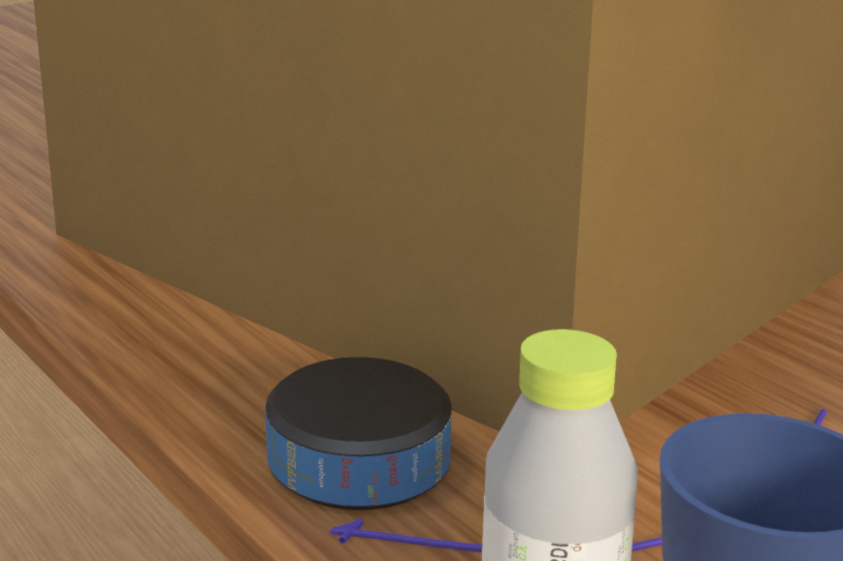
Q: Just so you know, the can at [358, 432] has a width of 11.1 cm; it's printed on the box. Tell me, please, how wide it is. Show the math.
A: Actual size = 11.1 cm (as stated)
There's nothing to calculate: the width is 11.1 cm.
